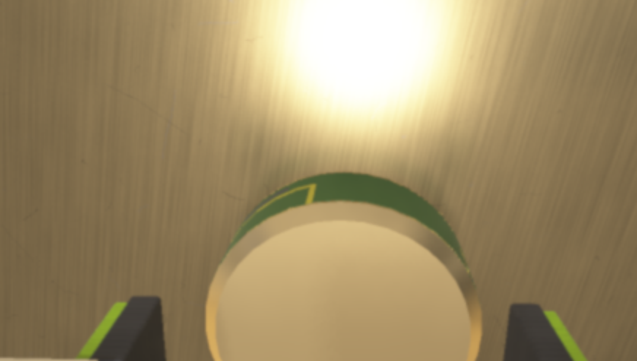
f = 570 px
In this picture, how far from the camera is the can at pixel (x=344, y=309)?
6.7 inches

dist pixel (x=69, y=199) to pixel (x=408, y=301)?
4.8 inches

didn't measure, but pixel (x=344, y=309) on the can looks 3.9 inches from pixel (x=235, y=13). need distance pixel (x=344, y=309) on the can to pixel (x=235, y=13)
3.8 inches

